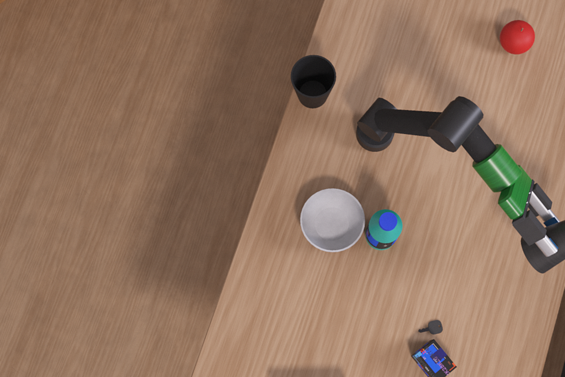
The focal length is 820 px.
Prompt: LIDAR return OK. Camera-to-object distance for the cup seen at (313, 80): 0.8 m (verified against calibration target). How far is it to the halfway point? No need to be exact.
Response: 0.4 m.

